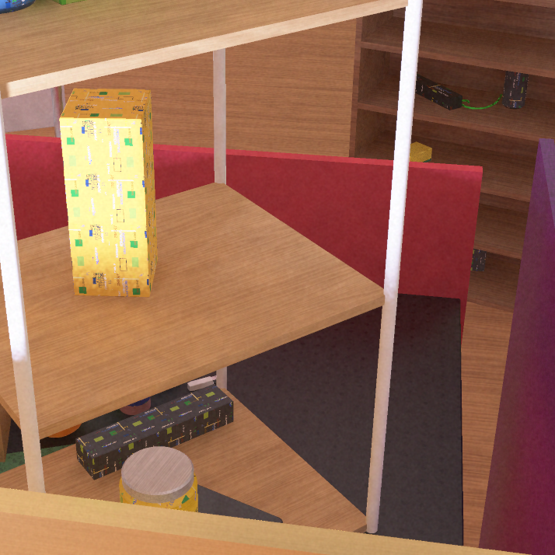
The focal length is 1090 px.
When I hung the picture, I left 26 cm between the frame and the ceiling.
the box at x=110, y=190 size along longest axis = 20.9 cm.
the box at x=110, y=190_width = 8.7 cm.
